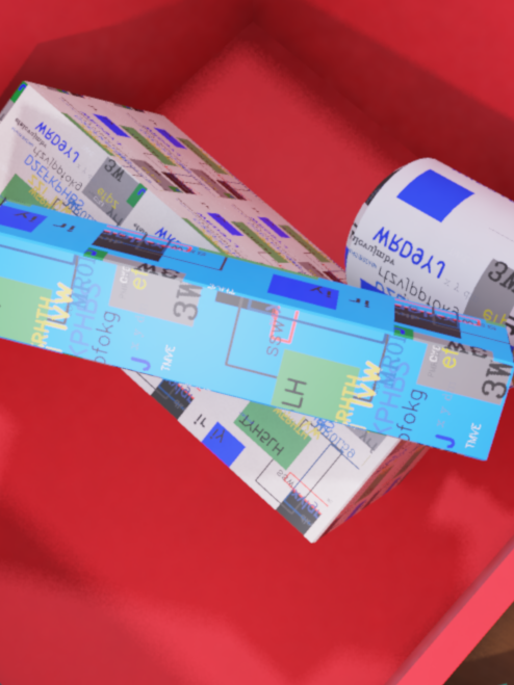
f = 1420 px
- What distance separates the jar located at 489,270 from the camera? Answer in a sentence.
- The camera depth at the jar located at 489,270 is 58 cm.
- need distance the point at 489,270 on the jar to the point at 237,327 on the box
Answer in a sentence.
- Measured point to point, the point at 489,270 on the jar and the point at 237,327 on the box are 13.3 cm apart.
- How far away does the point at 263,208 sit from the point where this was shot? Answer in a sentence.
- The point at 263,208 sits 67.7 cm from the camera.
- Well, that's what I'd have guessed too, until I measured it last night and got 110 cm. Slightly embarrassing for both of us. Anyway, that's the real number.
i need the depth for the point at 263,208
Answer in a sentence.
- The camera sees the point at 263,208 at a depth of 110 cm.
